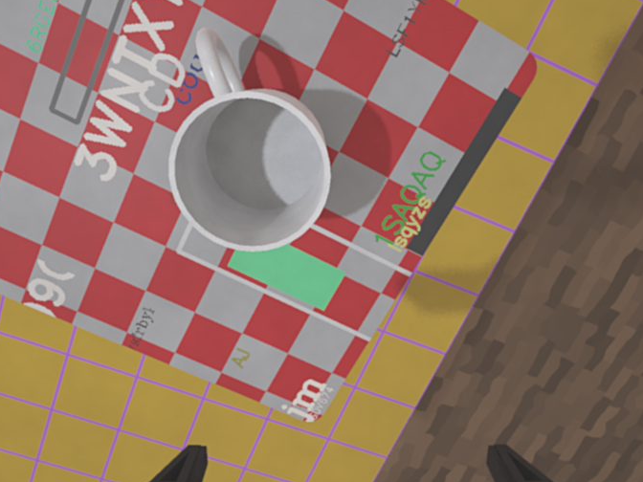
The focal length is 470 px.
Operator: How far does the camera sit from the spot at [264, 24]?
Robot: 30 centimeters.
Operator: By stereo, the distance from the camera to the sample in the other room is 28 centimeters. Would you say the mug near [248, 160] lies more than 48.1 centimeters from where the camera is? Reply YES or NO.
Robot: NO.
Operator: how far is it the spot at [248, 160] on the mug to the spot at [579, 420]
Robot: 161.9 centimeters.
